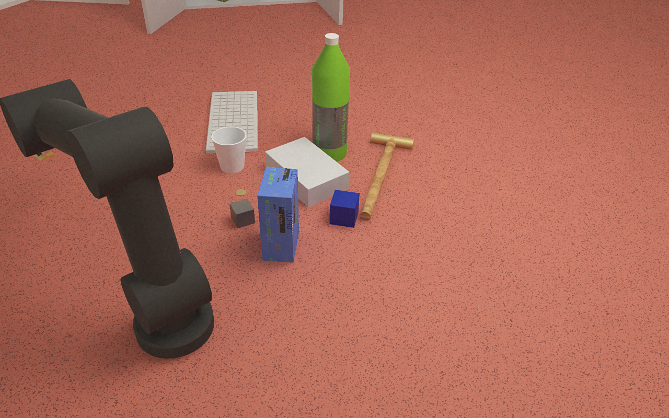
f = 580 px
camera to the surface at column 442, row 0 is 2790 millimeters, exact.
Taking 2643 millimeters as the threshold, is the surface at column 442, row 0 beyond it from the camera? yes
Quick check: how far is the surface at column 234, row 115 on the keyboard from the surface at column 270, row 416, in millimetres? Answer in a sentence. The surface at column 234, row 115 on the keyboard and the surface at column 270, row 416 are 1075 millimeters apart.
